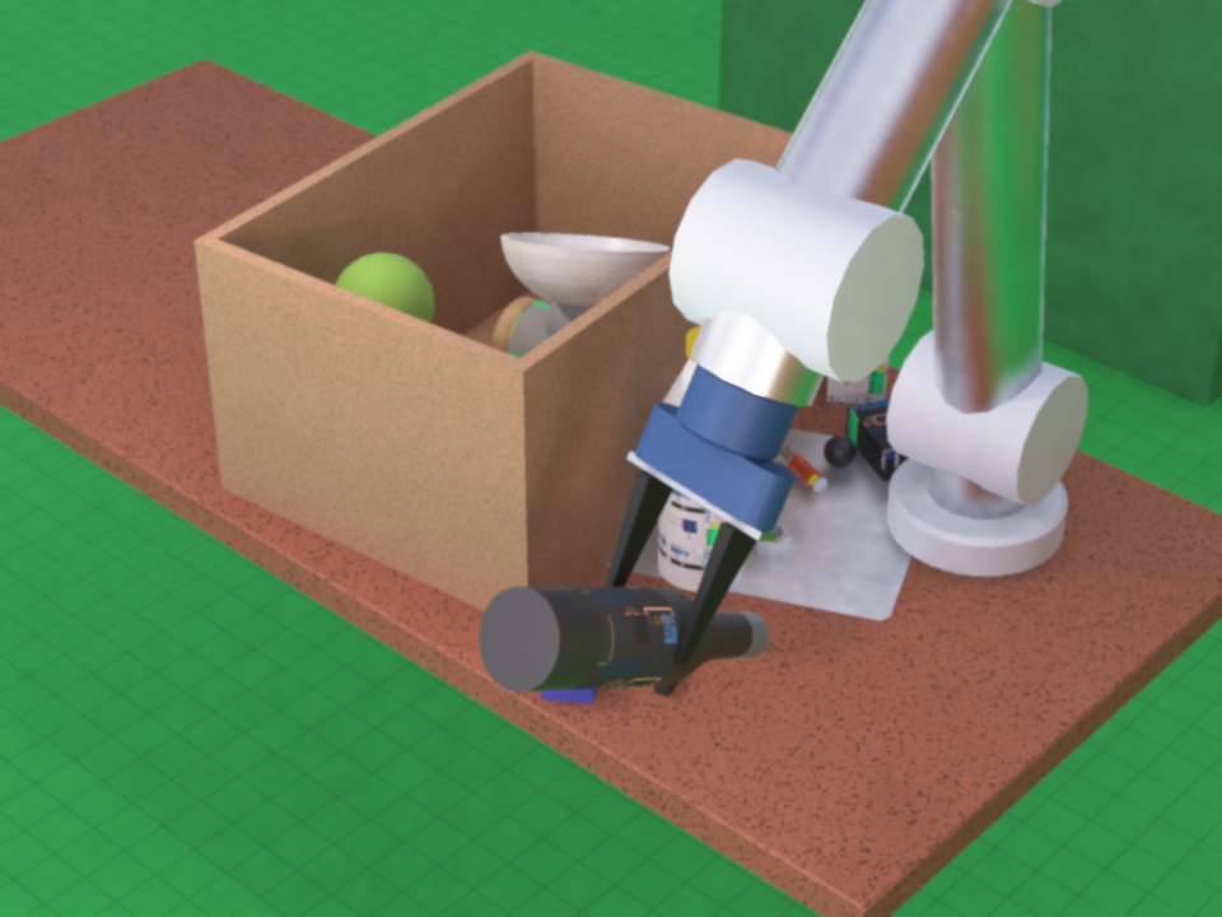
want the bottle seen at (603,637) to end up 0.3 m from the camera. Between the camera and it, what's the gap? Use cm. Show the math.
True span ≈ 5.8 cm
Edges: (623, 587), (623, 687)
Apparent span = 687 − 587 = 100 px
Focal length ≈ 2340 px
Depth = focal length × true span ÷ apparent span = 2340 × 5.8 ÷ 100 = 135.7 cm
